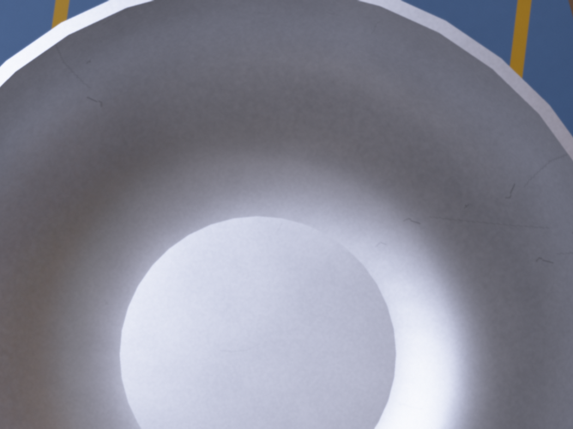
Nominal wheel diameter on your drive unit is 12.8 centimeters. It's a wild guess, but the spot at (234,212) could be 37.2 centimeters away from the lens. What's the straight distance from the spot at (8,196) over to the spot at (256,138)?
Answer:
About 6.1 centimeters apart.
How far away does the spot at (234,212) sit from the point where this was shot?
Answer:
About 40.2 centimeters from the camera.
